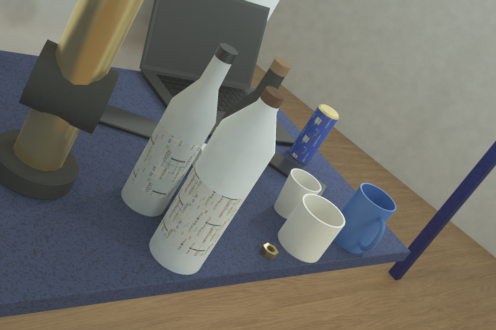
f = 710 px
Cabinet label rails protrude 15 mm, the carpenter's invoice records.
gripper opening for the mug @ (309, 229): 86 mm
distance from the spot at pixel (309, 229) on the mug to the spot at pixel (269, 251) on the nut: 84 mm
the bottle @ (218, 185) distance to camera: 982 mm
